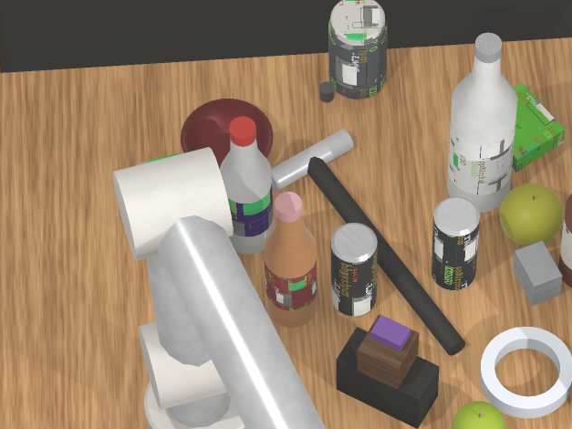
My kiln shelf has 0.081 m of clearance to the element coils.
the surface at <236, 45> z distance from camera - 4.16 m
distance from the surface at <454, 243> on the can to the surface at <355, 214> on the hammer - 0.17 m
